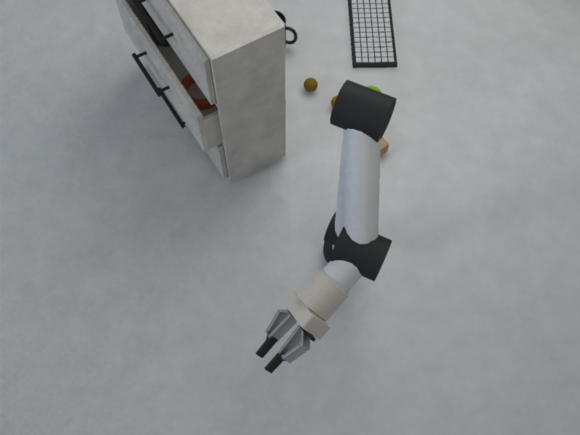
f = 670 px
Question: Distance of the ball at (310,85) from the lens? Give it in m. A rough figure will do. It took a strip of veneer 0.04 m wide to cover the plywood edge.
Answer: Around 1.9 m.

